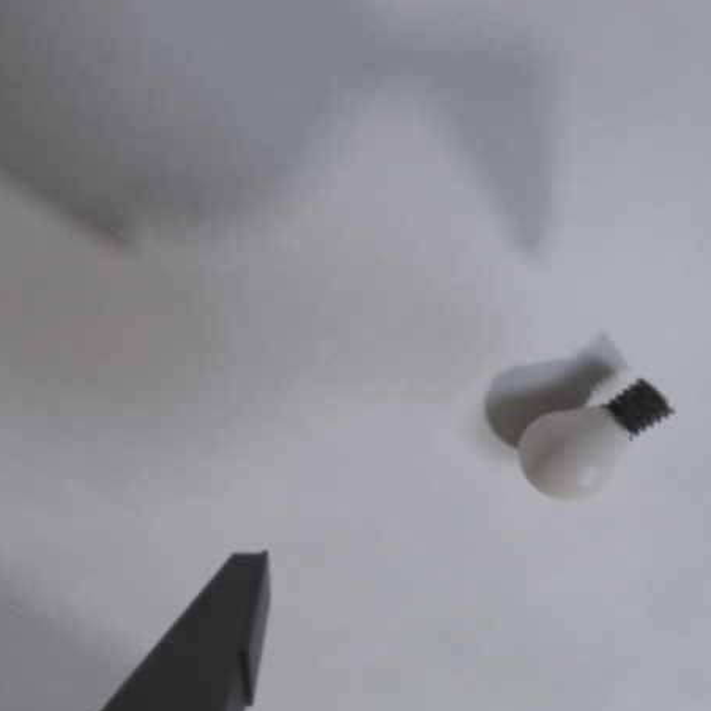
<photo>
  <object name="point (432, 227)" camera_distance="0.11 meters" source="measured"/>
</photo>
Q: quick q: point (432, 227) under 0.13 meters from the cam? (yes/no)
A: yes
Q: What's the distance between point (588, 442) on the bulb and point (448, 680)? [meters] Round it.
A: 0.12
